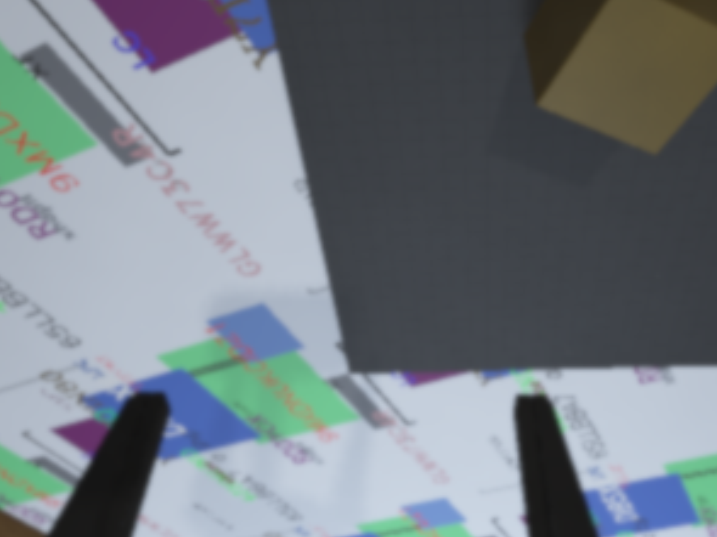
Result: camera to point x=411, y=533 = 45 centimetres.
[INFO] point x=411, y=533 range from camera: 45 centimetres
